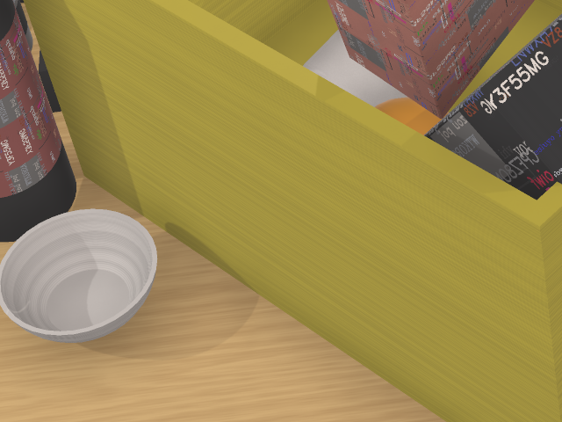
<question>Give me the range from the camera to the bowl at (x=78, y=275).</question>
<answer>It's 121 cm away.</answer>
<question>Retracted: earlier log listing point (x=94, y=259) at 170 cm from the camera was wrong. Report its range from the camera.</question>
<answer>About 121.2 cm from the camera.</answer>
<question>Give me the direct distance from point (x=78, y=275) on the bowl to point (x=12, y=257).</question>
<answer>Around 4.3 cm.</answer>
